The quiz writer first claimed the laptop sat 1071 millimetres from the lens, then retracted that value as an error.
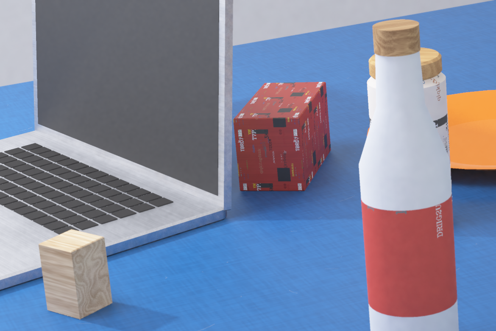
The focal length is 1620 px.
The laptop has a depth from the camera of 1567 millimetres.
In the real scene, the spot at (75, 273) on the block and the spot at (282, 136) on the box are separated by 303 millimetres, point to point.
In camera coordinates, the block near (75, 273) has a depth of 1209 millimetres.
